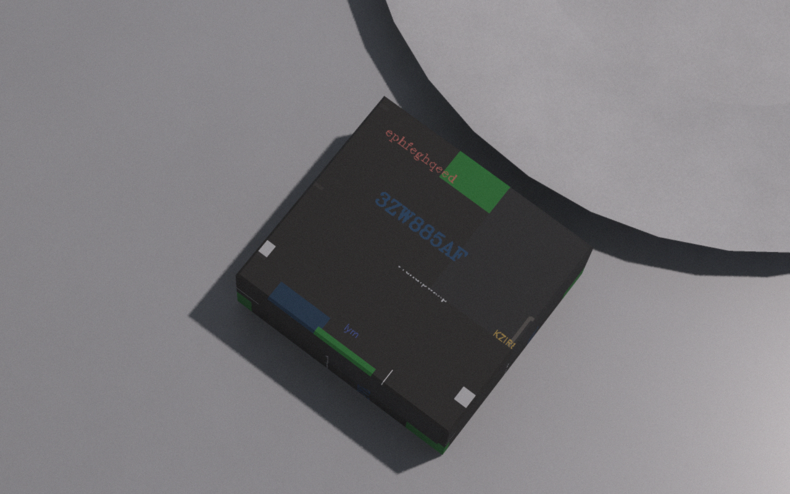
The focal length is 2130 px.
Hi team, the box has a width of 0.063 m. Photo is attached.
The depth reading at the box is 0.496 m.
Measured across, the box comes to 0.063 m.
